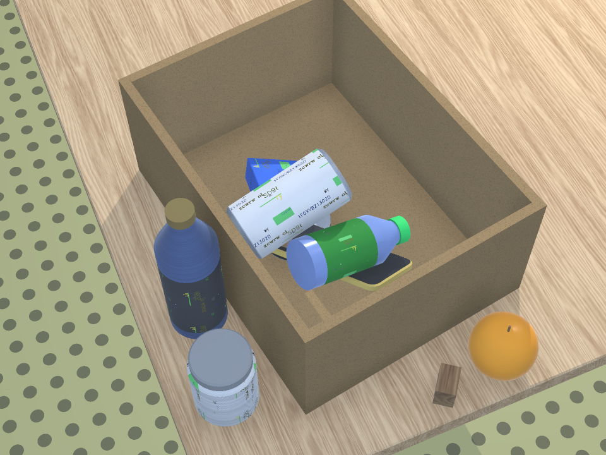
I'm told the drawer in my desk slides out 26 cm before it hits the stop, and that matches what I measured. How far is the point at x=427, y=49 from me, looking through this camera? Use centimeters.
Around 141 cm.
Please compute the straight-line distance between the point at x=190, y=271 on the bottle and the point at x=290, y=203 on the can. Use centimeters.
Around 12 cm.
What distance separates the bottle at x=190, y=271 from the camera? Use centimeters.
Around 104 cm.
